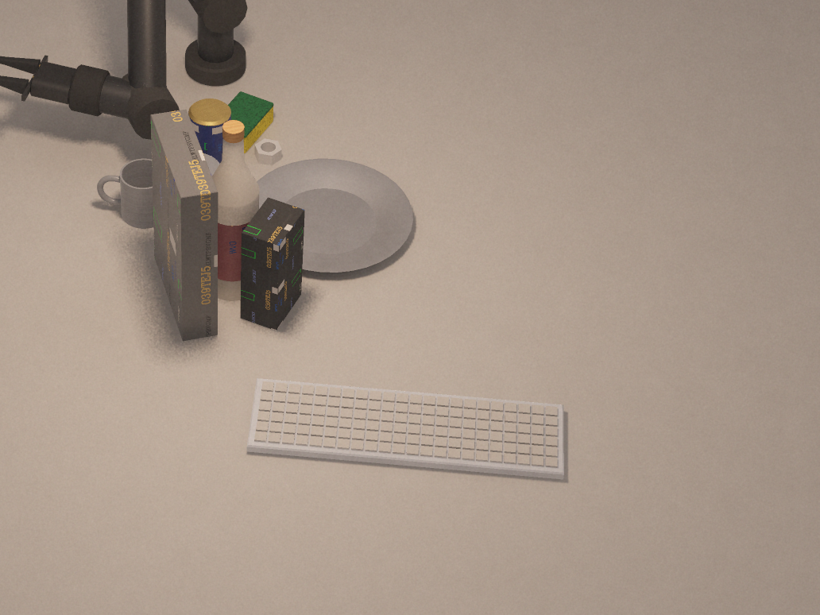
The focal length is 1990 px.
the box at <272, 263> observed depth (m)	2.81
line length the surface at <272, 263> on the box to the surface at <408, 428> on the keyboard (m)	0.3
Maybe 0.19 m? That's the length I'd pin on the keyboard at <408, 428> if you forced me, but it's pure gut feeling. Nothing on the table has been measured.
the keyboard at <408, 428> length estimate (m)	0.43
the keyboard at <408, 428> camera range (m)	2.75
